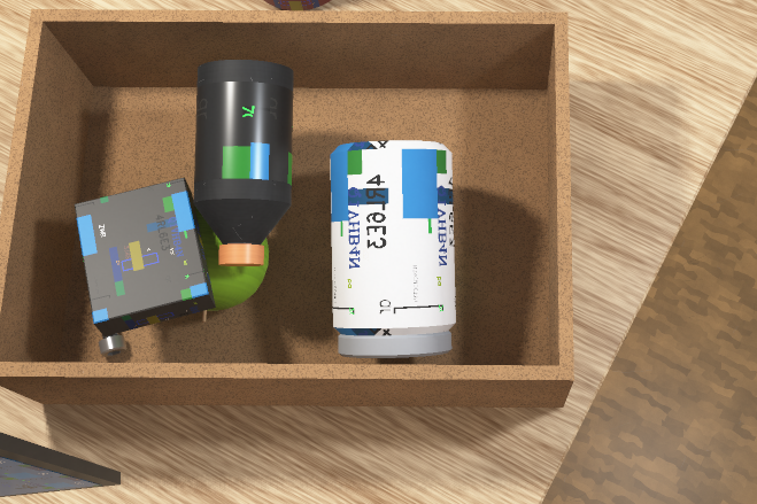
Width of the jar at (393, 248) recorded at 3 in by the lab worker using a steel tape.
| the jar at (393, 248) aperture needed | 3 in |
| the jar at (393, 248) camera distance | 29 in |
